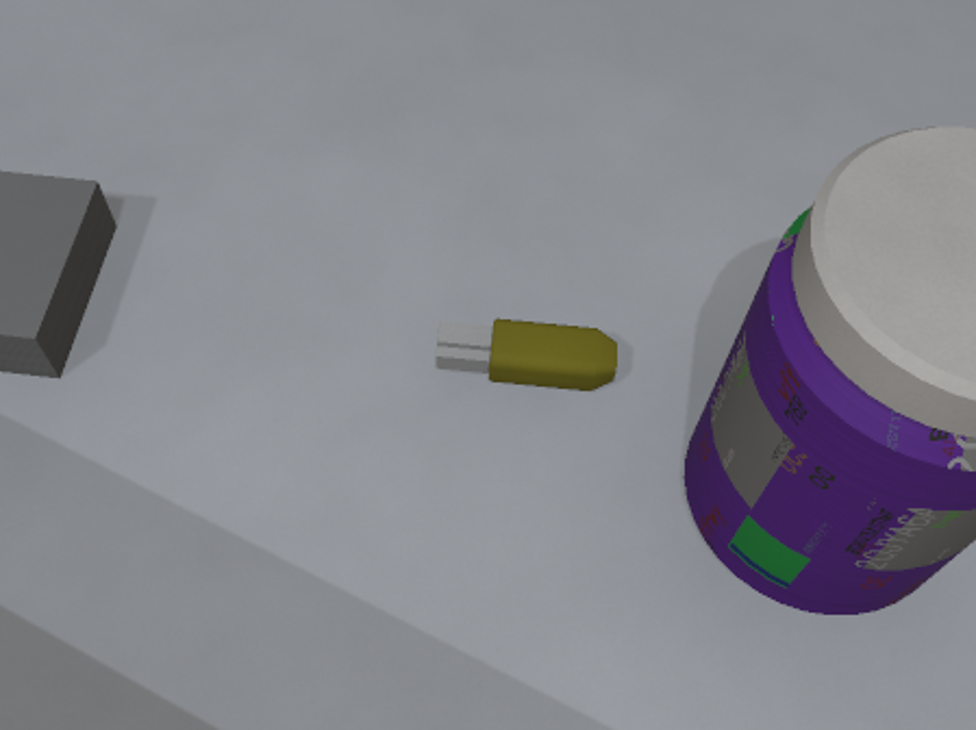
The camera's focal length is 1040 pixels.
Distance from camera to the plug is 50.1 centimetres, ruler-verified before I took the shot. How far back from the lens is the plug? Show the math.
Distance from the camera = 50.1 cm (given)
No estimate is needed, so the answer is 50.1 cm.
